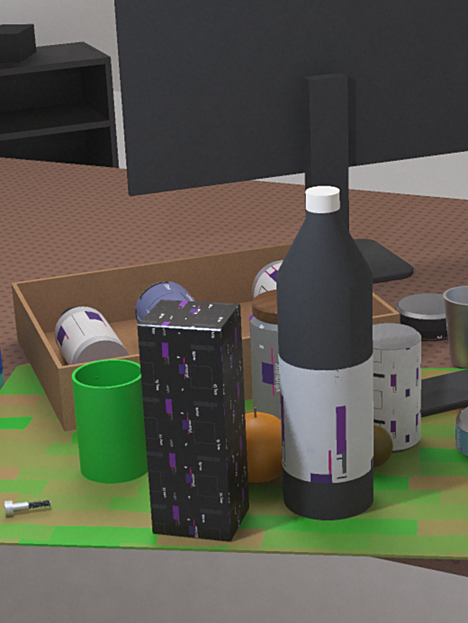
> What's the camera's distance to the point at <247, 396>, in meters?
Around 1.6 metres.
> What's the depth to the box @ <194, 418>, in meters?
Around 1.27 metres.
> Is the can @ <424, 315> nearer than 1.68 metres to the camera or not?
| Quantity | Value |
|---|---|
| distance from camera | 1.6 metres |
Yep.
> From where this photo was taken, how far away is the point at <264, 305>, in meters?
Around 1.36 metres.
